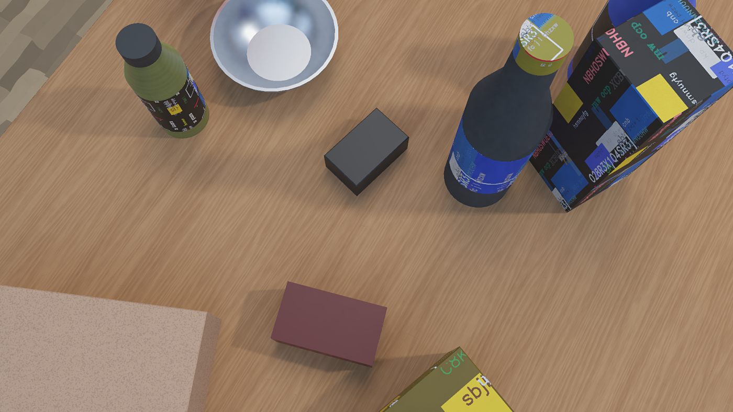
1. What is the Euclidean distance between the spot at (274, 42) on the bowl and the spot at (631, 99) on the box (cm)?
34.4
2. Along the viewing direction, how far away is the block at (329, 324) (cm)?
49.5
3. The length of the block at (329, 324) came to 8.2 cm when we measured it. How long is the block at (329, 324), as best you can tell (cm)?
8.2
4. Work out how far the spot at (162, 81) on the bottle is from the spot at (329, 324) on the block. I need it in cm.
23
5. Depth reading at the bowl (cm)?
60.4
